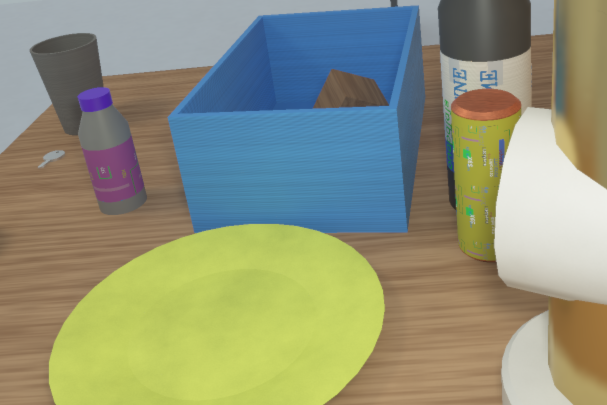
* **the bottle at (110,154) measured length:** 13 centimeters
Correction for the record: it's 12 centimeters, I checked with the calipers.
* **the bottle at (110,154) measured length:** 12 centimeters
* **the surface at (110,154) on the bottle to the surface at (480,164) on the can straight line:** 34 centimeters
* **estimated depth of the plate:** 50 centimeters
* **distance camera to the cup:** 81 centimeters
